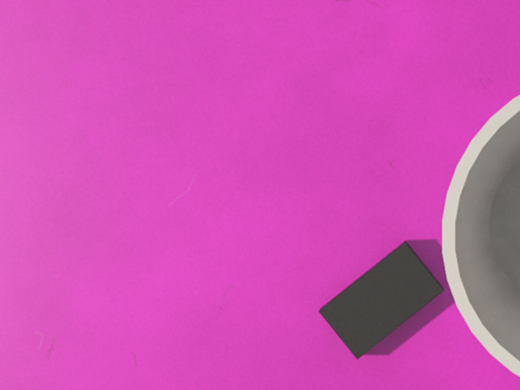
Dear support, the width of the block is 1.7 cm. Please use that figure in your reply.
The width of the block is 1.7 cm.
